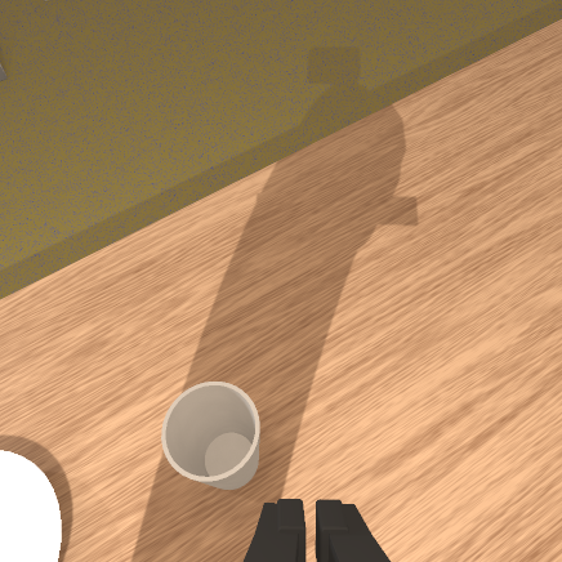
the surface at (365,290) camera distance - 0.49m
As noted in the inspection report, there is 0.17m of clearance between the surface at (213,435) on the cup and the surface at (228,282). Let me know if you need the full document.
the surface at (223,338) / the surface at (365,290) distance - 0.16m
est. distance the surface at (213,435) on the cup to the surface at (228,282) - 0.17m
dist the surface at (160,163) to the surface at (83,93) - 0.62m
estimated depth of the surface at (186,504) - 0.43m
